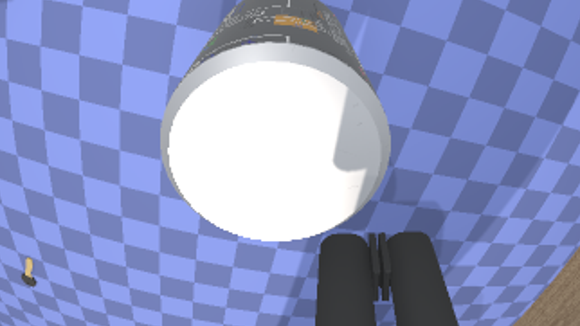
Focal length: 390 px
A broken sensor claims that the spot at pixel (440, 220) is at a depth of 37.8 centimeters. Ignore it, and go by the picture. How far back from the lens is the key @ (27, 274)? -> 32.6 centimeters.
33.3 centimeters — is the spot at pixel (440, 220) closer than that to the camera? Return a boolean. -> True
